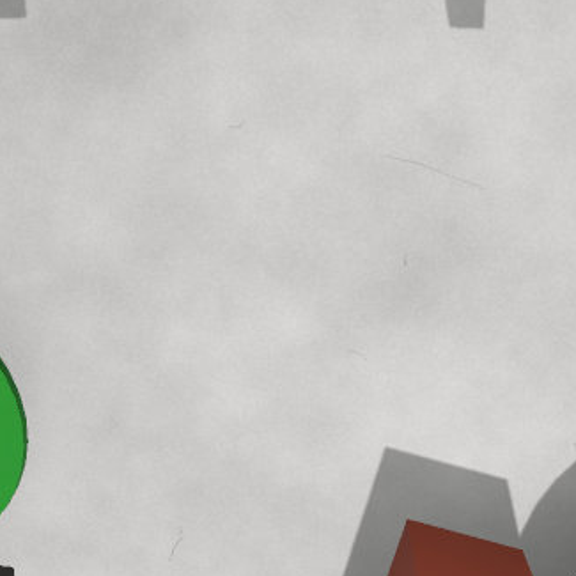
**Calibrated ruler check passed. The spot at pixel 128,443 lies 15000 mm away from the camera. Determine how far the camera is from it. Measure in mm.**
That 15000 mm doesn't fit this picture. I'd estimate 266 mm.

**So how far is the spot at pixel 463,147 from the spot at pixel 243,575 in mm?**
The distance is about 146 mm.

